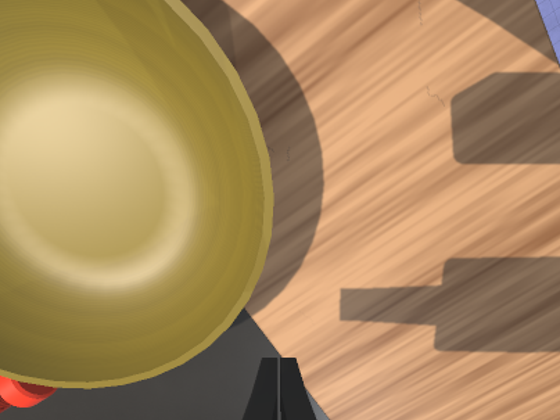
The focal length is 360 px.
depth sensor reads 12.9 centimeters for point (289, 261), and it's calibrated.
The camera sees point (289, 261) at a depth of 12.9 centimeters.
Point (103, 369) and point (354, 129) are 11.2 centimeters apart.
